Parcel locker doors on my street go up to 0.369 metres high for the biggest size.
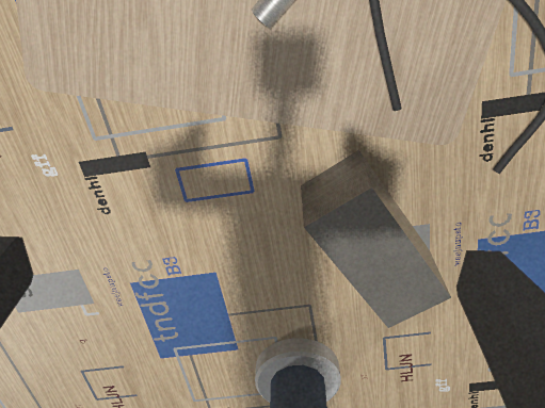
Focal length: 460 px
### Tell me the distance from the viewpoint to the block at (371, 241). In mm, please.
344 mm.

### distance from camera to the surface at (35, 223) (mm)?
418 mm.

